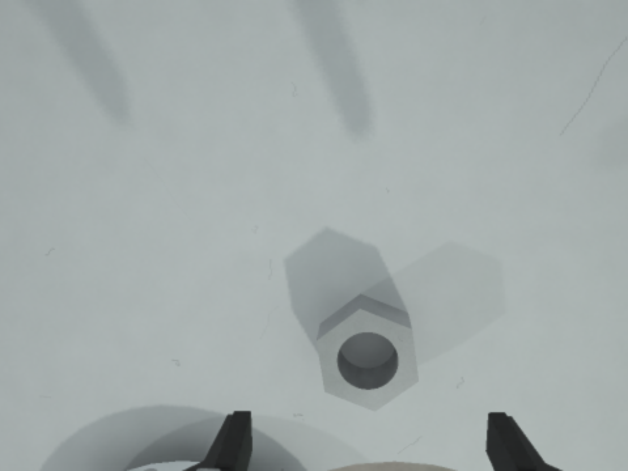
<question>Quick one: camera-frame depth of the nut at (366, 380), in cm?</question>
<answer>23.2</answer>
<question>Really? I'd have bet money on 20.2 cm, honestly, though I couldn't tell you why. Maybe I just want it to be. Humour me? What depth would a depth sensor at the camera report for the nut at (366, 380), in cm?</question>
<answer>23.2</answer>
